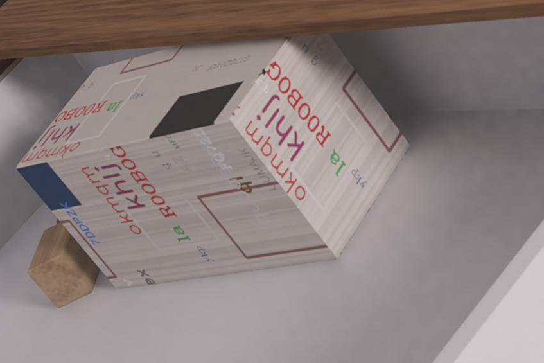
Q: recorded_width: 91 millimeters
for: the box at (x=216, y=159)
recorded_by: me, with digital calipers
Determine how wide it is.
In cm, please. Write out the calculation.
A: Real size ~ 9.1 cm (as stated)
So the width is 9.1 cm.
